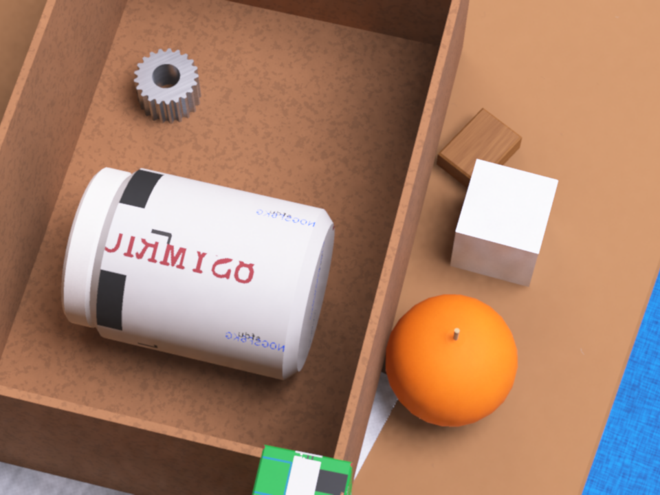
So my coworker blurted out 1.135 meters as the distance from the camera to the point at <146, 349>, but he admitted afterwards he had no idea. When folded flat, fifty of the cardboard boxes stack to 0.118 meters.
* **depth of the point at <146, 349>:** 0.873 meters
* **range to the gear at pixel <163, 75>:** 0.929 meters
